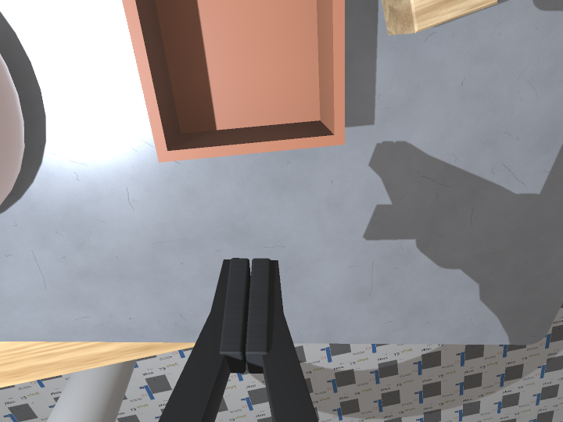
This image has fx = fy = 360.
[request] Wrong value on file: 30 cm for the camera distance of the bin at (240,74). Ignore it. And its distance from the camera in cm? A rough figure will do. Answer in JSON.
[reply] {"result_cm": 25}
